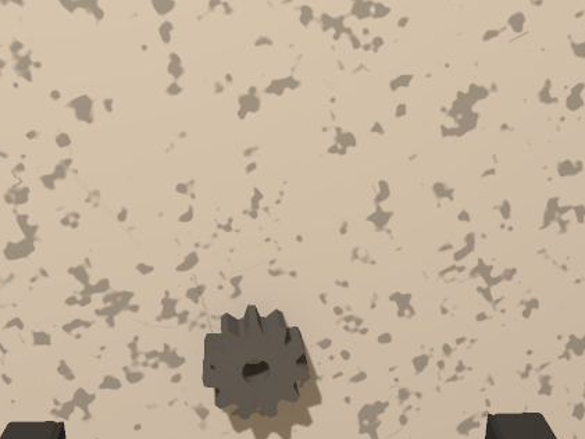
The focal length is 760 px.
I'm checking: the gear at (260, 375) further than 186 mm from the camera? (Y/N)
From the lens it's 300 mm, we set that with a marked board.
Y.

